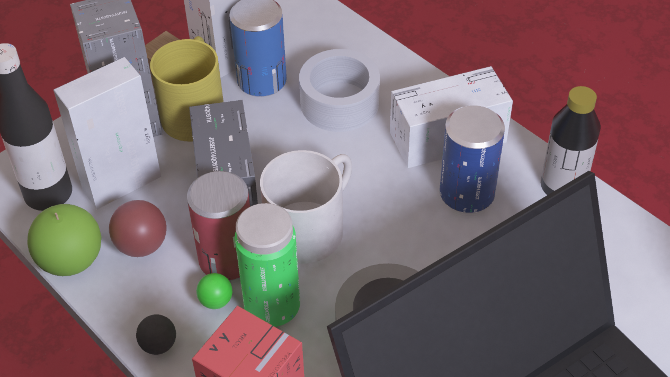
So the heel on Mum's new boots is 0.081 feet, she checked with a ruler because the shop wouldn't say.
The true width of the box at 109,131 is 0.3 feet.
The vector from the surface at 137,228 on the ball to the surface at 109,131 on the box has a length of 0.4 feet.
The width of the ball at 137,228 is 0.2 feet.
